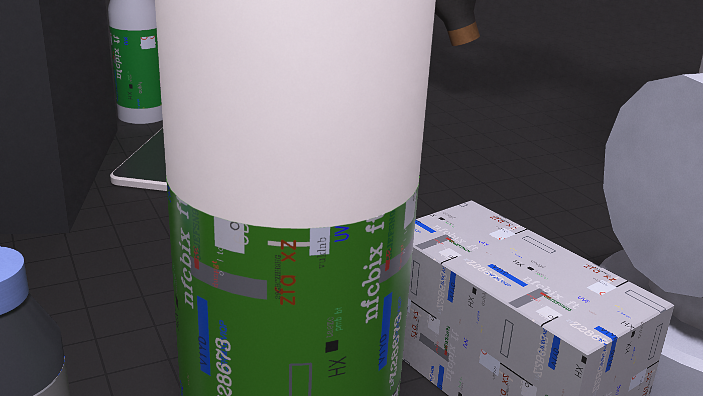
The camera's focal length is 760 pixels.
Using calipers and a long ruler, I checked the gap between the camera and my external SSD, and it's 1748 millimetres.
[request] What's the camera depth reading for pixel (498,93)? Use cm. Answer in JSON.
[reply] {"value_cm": 87}
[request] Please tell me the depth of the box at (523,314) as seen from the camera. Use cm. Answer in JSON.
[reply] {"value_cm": 34}
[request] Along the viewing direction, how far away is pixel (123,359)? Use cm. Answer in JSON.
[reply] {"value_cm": 41.2}
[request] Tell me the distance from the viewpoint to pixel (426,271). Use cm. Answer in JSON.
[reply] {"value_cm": 38.7}
